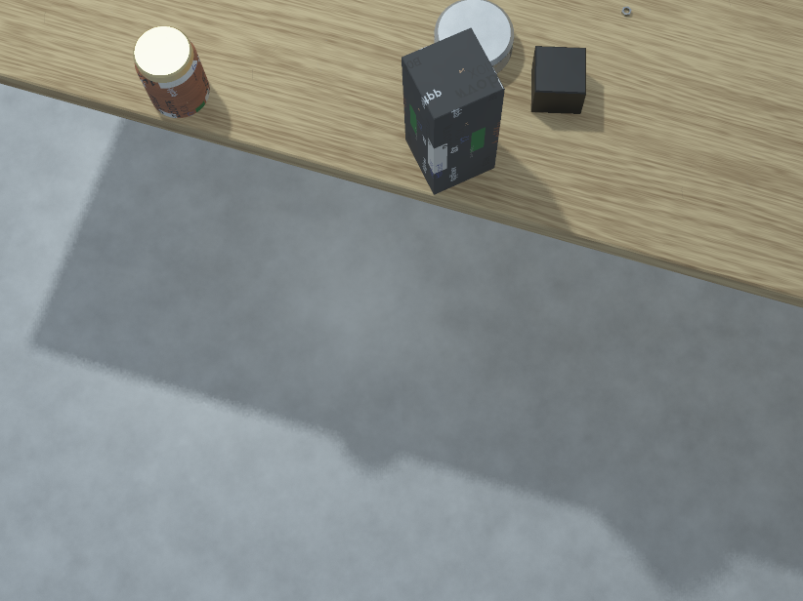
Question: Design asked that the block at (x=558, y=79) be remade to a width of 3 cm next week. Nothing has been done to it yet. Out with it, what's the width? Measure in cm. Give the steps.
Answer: Distance from the camera ≈ 127.9 cm
Opposite edges: (531, 80), (585, 80)
Size in pixels = 585 - 531 = 54 px
Focal length ≈ 1240 px
True size = distance from the camera * size in pixels / focal length = 127.9 * 54 / 1240 = 5.6 cm
